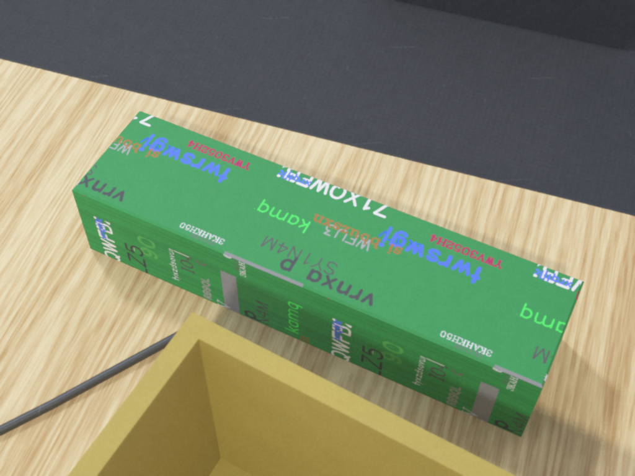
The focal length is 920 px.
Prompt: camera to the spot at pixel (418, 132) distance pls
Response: About 58.4 inches from the camera.

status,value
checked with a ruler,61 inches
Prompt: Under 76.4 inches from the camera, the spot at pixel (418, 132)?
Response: yep

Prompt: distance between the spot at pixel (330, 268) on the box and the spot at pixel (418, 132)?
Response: I get 49.1 inches.

